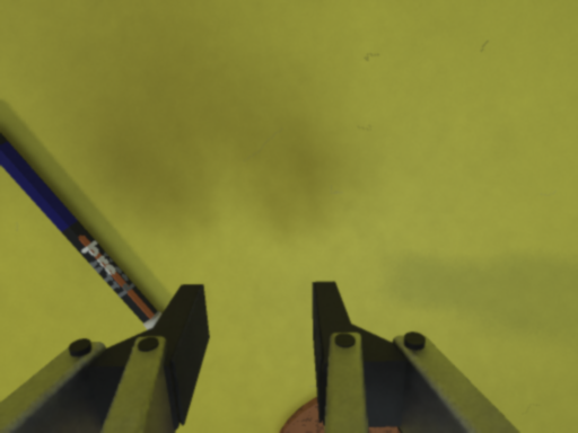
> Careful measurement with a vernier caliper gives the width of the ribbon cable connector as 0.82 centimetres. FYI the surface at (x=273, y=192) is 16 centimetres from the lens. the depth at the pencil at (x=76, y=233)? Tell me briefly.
15.9 centimetres.
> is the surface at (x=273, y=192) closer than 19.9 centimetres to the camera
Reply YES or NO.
YES
